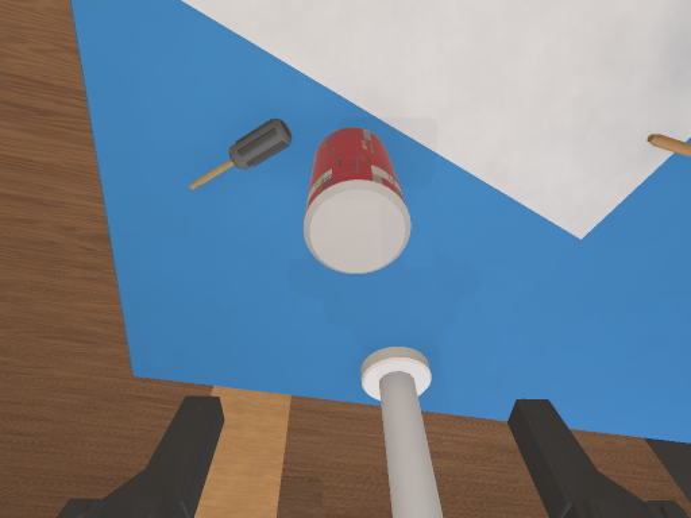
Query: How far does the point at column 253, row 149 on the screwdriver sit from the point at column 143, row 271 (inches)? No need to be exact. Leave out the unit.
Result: 8
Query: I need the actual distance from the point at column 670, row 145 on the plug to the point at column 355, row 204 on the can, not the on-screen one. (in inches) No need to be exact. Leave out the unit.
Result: 11
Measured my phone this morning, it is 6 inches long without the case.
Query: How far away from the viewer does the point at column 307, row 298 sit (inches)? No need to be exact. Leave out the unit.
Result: 16
